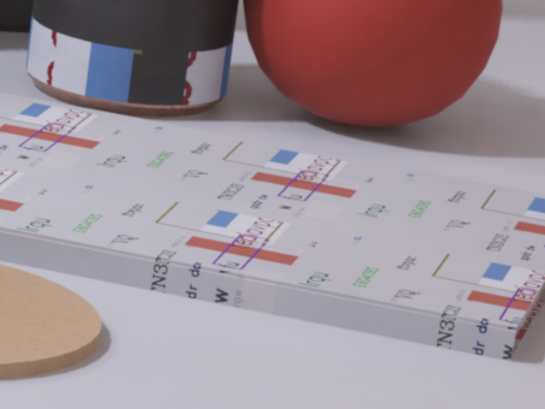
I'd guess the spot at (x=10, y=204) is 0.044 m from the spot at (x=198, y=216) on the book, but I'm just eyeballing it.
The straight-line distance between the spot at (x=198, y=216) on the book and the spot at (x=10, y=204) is 0.054 m.
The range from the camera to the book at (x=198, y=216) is 1.014 m.
